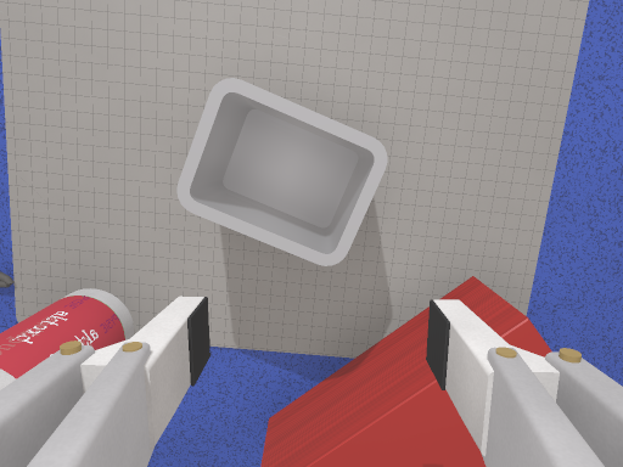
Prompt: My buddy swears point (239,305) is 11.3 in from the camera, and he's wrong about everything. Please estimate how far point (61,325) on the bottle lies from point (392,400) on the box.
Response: 8 in

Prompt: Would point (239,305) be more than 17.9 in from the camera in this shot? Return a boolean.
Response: false

